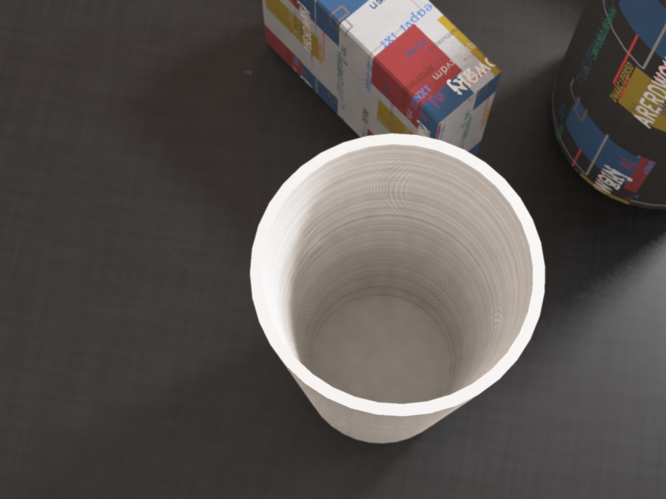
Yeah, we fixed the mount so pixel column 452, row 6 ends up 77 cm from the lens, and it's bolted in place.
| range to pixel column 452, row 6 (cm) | 77 |
